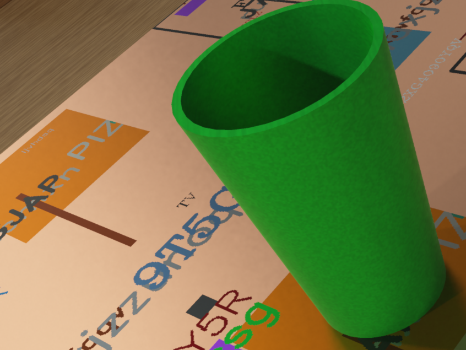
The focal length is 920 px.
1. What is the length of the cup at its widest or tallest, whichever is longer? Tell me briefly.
close to 11 centimetres
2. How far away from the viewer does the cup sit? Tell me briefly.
That's 25.2 centimetres.
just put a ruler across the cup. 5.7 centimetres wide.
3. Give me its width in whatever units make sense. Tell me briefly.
From what you told me, 5.7 centimetres.
